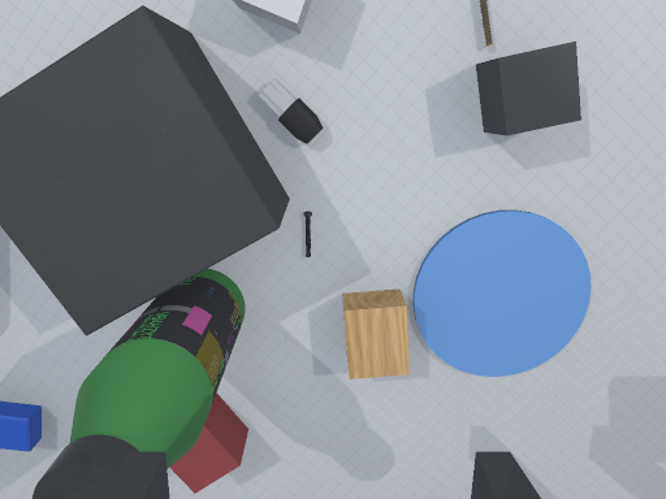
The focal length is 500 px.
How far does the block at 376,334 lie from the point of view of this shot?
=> 10.5 inches.
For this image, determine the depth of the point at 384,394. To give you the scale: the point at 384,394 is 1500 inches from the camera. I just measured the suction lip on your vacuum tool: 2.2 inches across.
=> About 12.1 inches, going by the photo. Is 1500 inches a typo?
